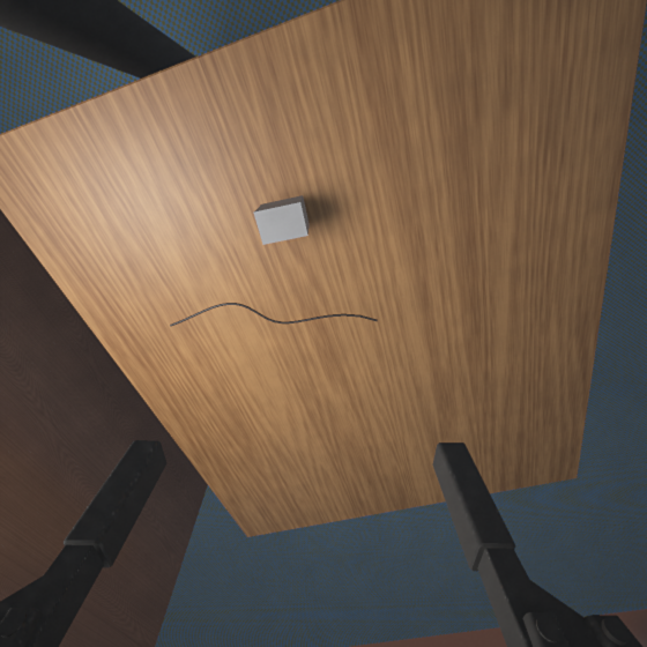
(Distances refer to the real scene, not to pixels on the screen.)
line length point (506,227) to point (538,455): 488 mm
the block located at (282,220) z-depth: 360 mm
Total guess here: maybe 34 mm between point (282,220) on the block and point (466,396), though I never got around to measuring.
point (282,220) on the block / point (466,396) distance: 435 mm
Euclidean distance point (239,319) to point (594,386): 2006 mm
